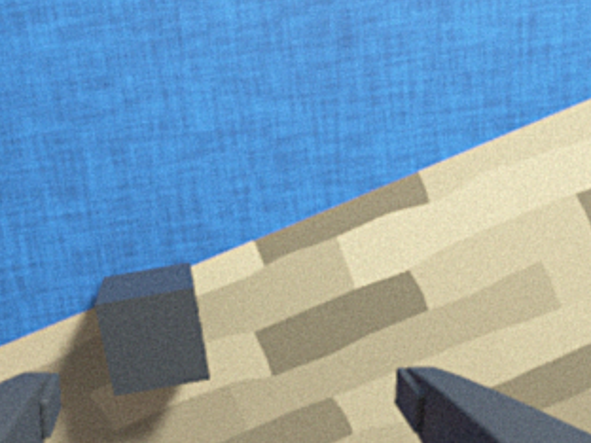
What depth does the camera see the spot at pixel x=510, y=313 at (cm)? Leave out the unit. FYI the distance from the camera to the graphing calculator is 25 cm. 34.1
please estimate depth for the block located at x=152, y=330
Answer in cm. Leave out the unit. 26.6
